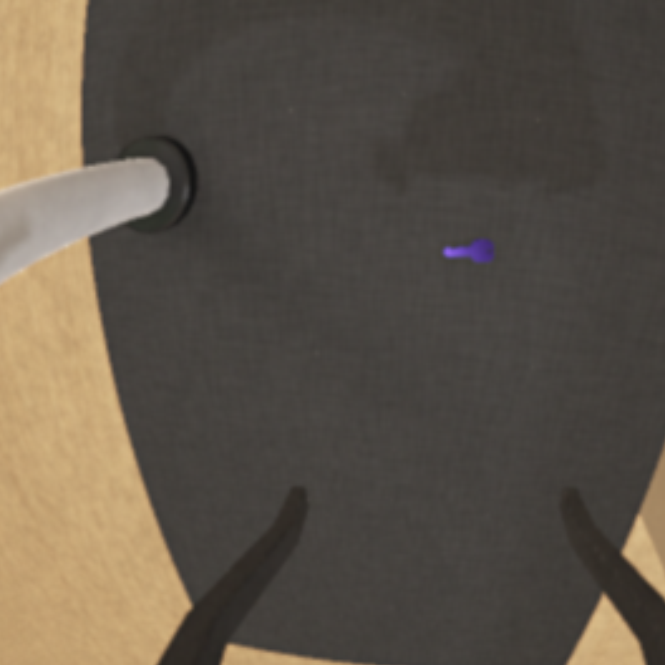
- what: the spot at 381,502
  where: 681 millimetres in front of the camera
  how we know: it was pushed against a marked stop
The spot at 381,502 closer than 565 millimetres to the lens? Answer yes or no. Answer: no
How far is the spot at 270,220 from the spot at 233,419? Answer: about 290 millimetres
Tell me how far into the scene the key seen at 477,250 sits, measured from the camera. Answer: about 518 millimetres
